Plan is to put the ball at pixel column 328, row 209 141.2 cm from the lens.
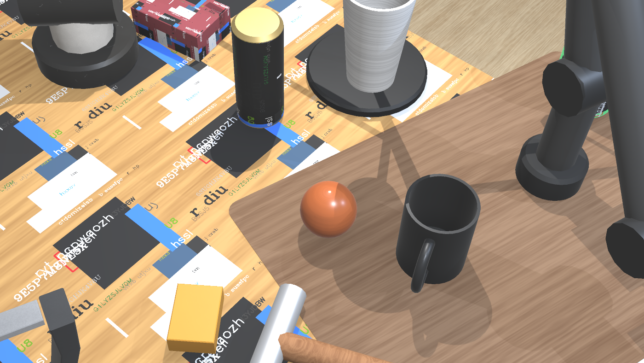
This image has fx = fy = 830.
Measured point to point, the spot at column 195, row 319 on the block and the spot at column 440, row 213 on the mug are 26.1 cm apart.
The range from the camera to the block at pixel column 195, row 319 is 75 cm.
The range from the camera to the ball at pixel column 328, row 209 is 79.5 cm.
